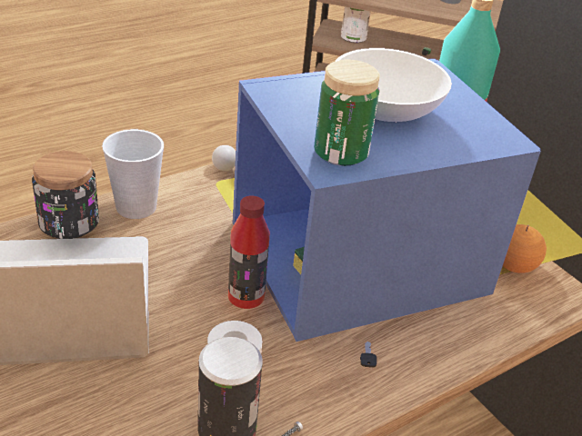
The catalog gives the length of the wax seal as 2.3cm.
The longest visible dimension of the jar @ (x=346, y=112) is 11.8cm.
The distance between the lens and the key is 97.2cm.
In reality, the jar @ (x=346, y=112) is 6.3cm wide.
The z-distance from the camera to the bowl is 102.9cm.
